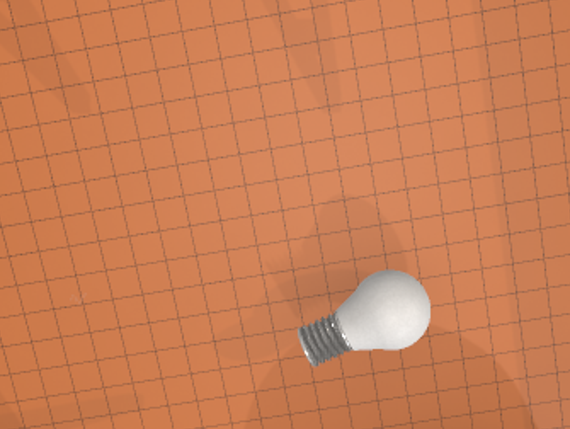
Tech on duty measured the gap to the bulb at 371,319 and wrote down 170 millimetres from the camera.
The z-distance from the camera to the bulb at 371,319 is 170 millimetres.
